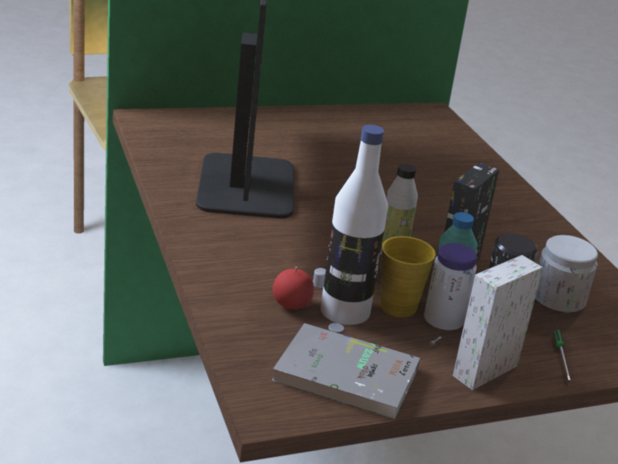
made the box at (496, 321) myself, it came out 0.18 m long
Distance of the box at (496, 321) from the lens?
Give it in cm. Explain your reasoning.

Actual size: about 18.0 cm, as given
Opposite edges: (479, 385), (512, 259)
Apparent size = sqrt((512 - 479)^2 + (385 - 259)^2) = 130 px
Focal length: about 1000 px
Distance from the camera = focal length * actual size / apparent size = 1000 * 18.0 / 130 = 138.5 cm
